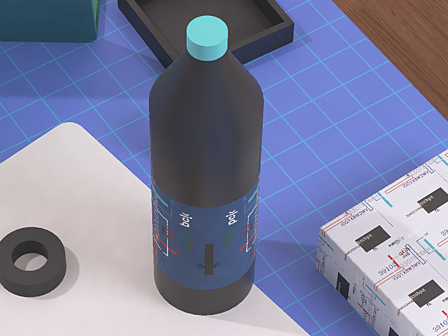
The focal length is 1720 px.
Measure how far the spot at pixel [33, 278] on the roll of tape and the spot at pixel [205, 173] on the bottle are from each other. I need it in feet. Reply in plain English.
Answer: A string stretched from the spot at pixel [33, 278] on the roll of tape to the spot at pixel [205, 173] on the bottle would measure 0.8 feet.
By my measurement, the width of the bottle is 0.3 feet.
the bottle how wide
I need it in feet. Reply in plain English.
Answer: The true width of the bottle is 0.3 feet.
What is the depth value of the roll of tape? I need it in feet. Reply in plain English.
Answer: The z-distance from the camera to the roll of tape is 5.2 feet.
